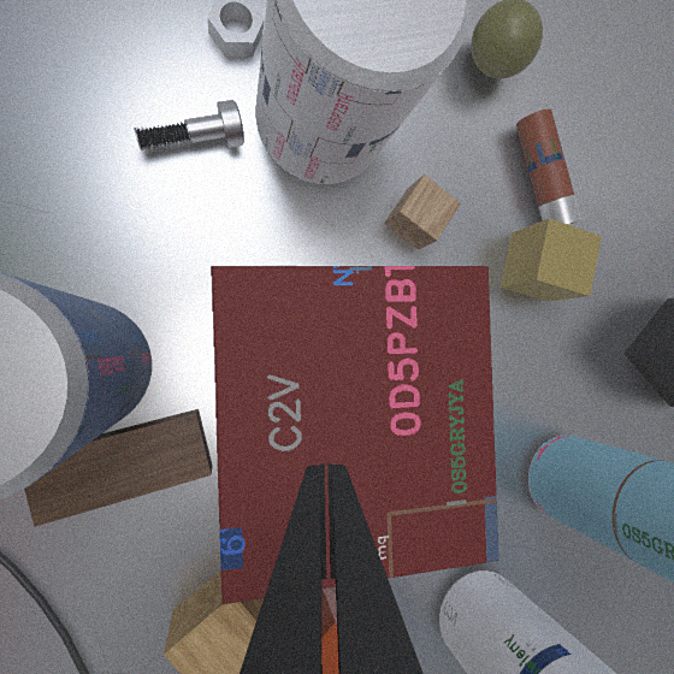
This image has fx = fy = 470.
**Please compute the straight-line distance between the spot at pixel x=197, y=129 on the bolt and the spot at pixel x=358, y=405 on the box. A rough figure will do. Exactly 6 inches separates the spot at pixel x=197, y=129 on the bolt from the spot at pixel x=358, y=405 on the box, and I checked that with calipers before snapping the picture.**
6 inches.

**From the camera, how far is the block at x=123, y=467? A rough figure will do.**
Approximately 8 inches.

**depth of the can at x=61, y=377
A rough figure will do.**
Approximately 5 inches.

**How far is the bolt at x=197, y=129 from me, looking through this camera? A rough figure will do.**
Approximately 9 inches.

